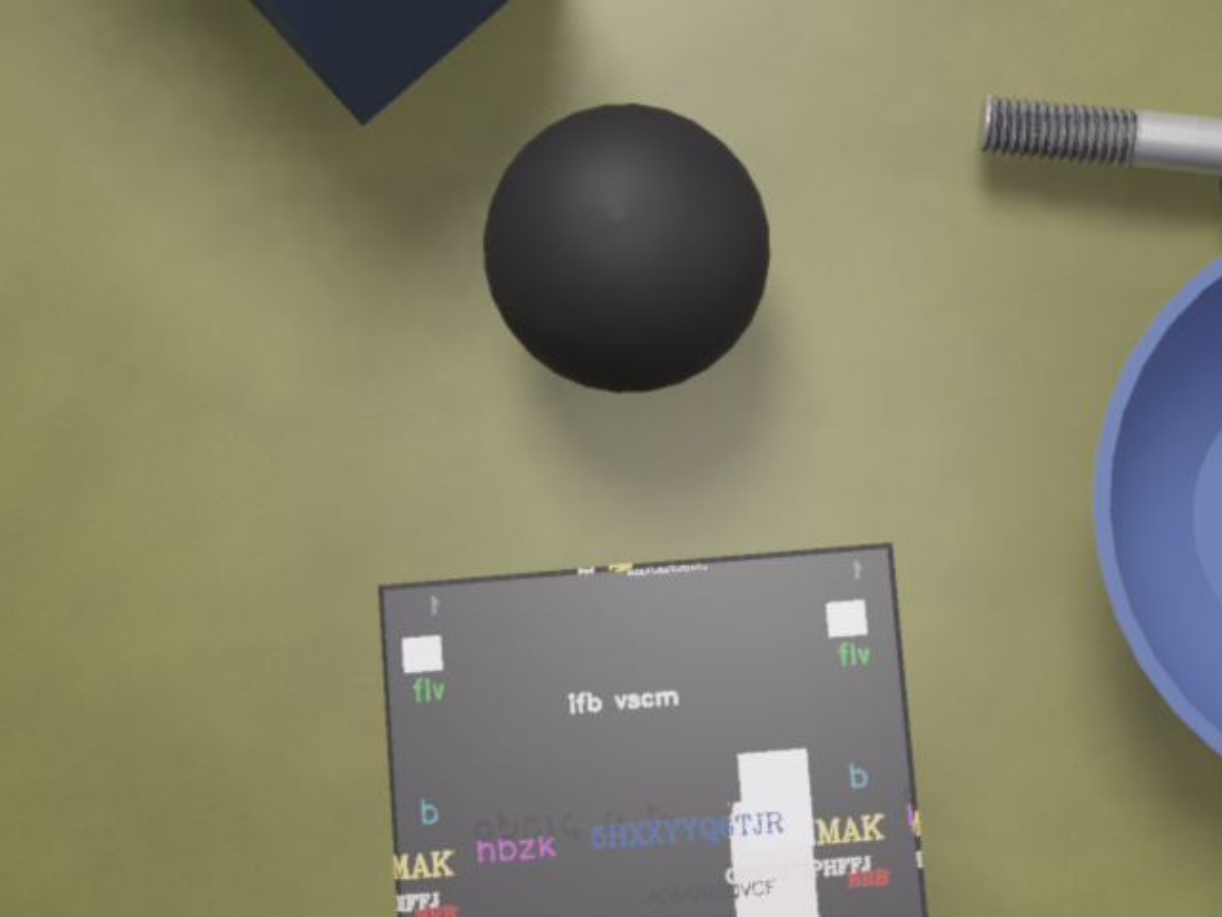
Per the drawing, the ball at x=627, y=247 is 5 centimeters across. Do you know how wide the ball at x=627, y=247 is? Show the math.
Real size = 5.0 cm (your figure)
No estimate is needed, so the answer is 5.0 cm.
